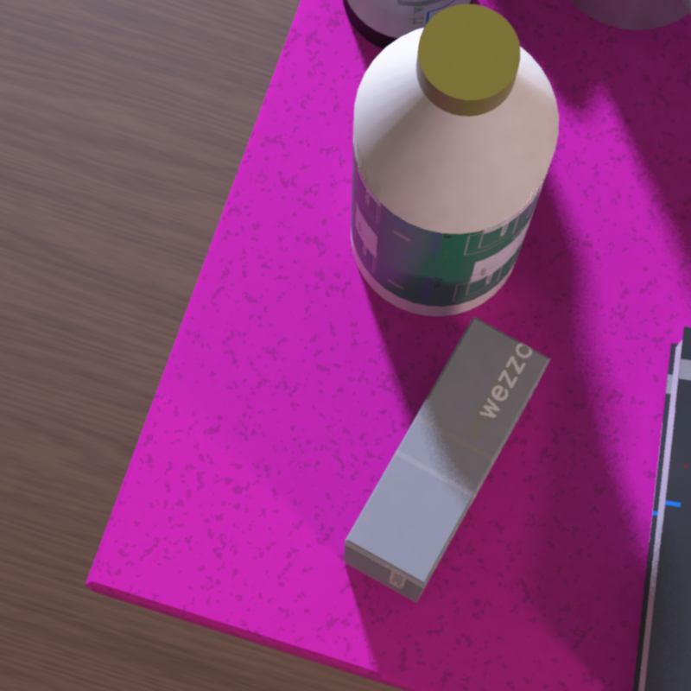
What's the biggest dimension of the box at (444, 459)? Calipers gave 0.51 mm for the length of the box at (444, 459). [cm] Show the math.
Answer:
0.51 mm can't be right, so I'll go by the picture.
Depth ≈ 62.7 cm
Endpoints: (376, 580), (511, 337)
Apparent size = sqrt((511 - 376)^2 + (580 - 337)^2) = 278 px
Focal length ≈ 1780 px
Actual size = depth * apparent size / focal length = 62.7 * 278 / 1780 = 9.8 cm
